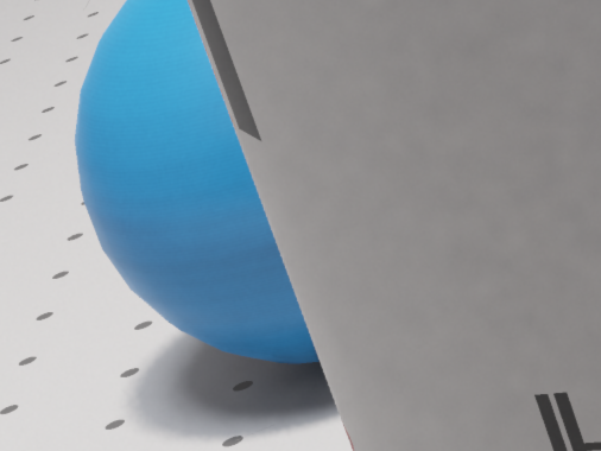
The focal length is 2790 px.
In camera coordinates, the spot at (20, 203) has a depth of 22.6 inches.
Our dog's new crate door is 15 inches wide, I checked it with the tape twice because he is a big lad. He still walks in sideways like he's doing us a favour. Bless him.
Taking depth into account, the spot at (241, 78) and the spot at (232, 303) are 7.4 inches apart.
